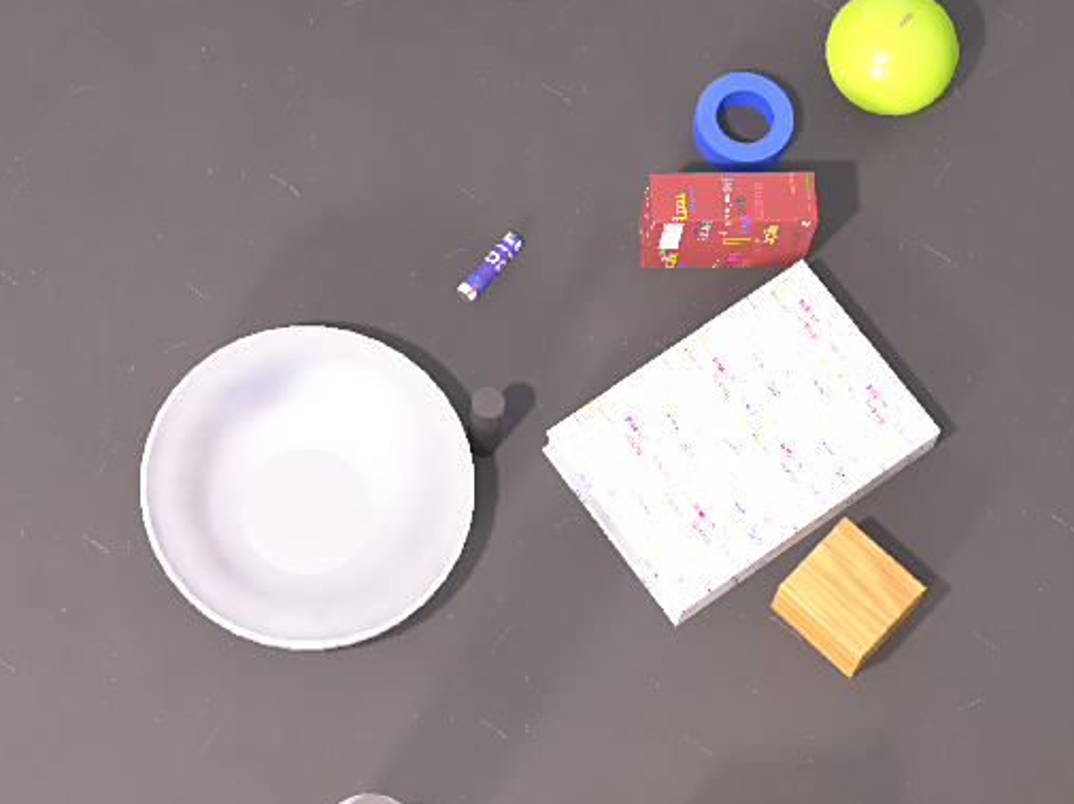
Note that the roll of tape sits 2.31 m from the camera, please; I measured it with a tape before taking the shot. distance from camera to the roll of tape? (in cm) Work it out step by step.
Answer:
Depth: about 231.0 cm (your figure)
So the depth is 231.0 cm.
